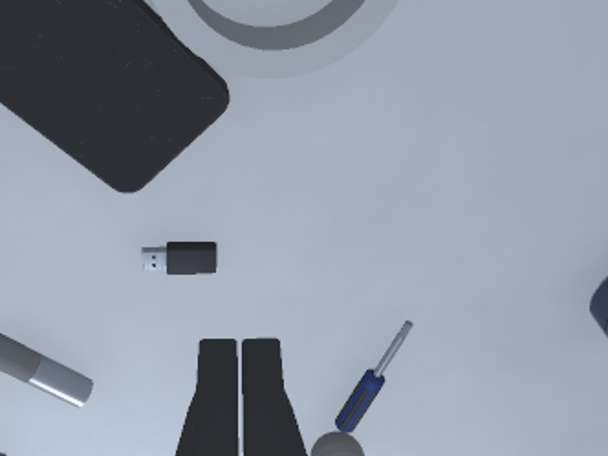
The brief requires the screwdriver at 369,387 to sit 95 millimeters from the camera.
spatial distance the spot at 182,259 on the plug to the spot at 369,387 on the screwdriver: 149 millimeters
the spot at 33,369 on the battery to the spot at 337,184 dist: 191 millimeters
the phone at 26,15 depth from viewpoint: 258 millimeters
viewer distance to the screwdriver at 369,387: 412 millimeters
